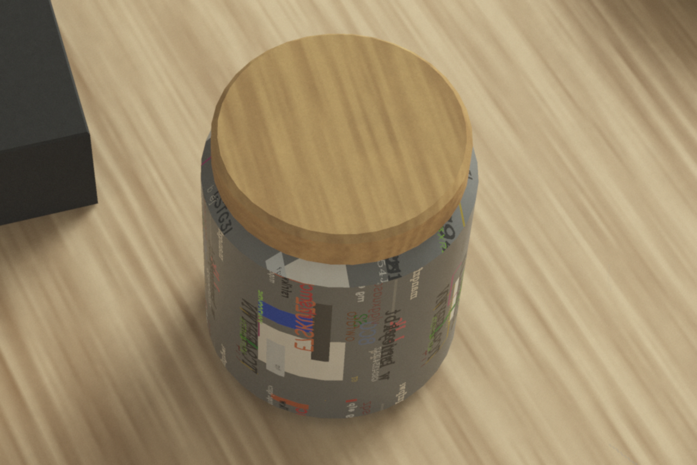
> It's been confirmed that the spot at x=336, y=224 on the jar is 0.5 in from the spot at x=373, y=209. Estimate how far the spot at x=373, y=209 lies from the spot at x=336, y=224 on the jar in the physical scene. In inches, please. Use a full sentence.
The straight-line distance between the spot at x=336, y=224 on the jar and the spot at x=373, y=209 is 0.5 in.
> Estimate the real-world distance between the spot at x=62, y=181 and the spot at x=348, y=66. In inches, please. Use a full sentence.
The distance from the spot at x=62, y=181 to the spot at x=348, y=66 is 5.5 in.
